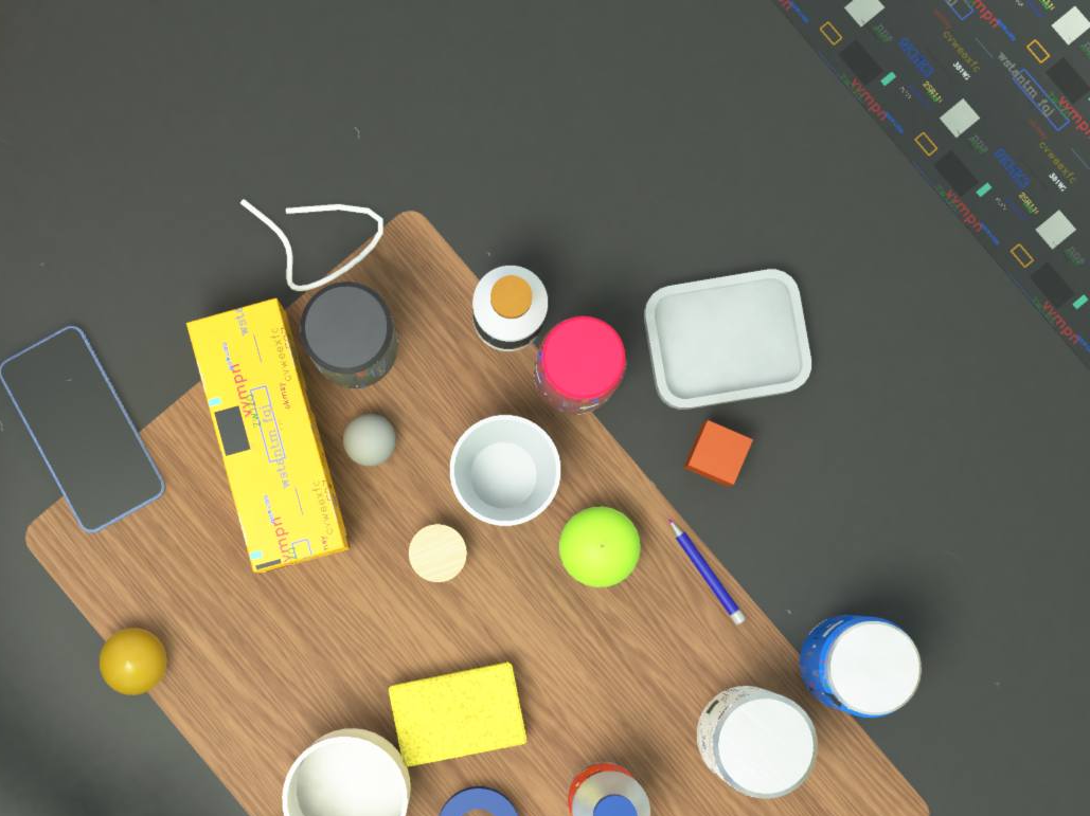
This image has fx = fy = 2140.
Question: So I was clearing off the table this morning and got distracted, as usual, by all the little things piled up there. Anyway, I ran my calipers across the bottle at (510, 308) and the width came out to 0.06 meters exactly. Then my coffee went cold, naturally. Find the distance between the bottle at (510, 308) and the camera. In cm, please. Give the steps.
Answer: Actual size = 6.0 cm (as stated)
Edge pixels: (472, 308), (547, 308)
Size in pixels = 547 - 472 = 75 px
Depth = focal length * actual size / size in pixels = 2140 * 6.0 / 75 = 171.2 cm
